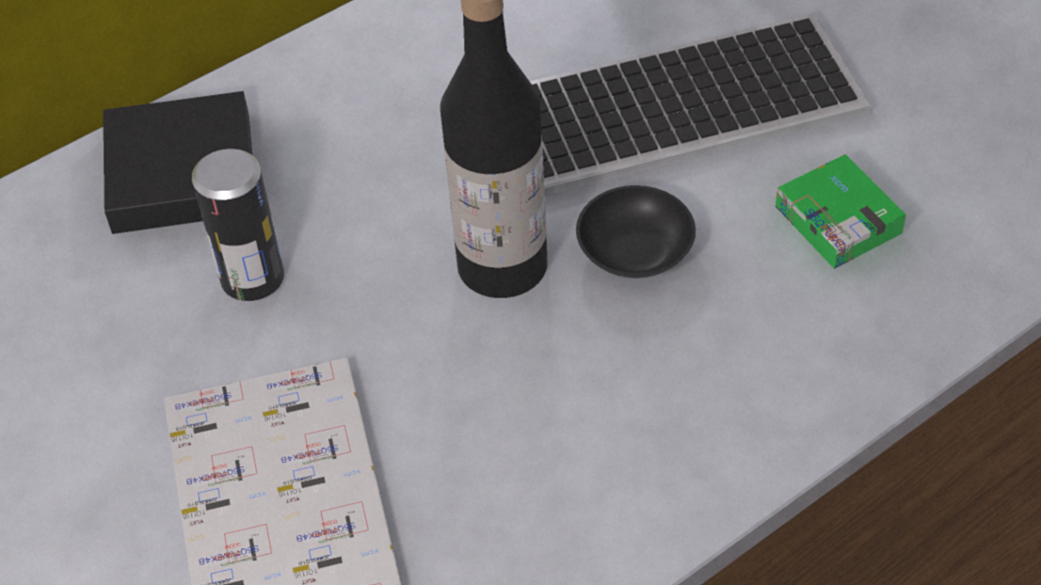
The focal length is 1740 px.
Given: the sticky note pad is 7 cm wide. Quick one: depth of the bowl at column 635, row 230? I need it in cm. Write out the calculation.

Real size ≈ 9.9 cm
Endpoints: (576, 231), (695, 231)
Size in the image = 695 - 576 = 119 px
Depth = focal length * real size / size in the image = 1740 * 9.9 / 119 = 144.8 cm
